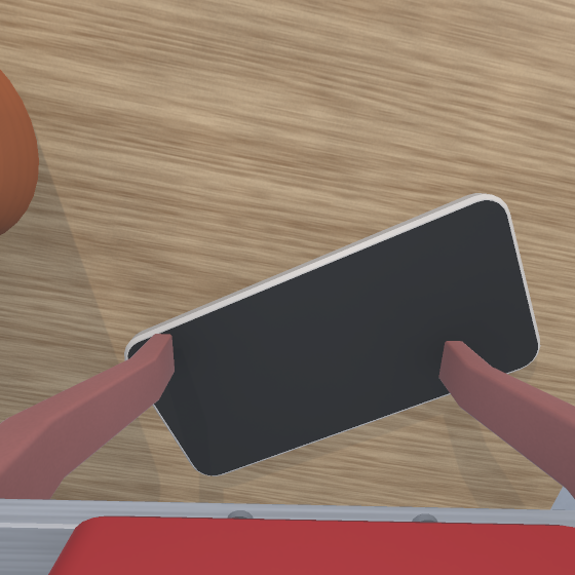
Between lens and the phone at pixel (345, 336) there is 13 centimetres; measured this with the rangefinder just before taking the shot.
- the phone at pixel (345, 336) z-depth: 13 centimetres
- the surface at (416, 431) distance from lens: 15.2 centimetres
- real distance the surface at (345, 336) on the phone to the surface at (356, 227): 3.7 centimetres
